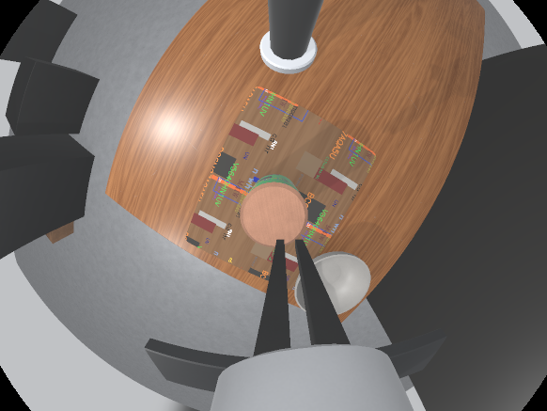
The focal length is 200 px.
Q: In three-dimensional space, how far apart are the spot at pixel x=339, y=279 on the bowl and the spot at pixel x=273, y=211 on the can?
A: 23.5 centimetres.
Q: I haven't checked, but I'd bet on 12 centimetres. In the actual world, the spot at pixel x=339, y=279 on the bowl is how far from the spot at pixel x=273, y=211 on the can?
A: 23.5 centimetres.
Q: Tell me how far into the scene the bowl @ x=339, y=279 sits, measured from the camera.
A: 34.8 centimetres.
